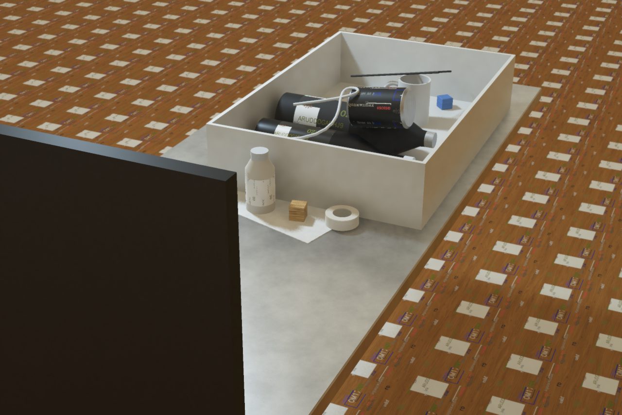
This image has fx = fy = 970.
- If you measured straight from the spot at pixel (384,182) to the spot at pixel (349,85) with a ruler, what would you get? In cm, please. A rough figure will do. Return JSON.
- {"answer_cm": 66}
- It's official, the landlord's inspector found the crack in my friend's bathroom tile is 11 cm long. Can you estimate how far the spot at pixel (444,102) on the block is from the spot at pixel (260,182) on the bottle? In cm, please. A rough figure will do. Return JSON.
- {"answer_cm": 61}
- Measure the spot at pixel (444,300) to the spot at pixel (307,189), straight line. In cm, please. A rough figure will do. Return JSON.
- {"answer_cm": 130}
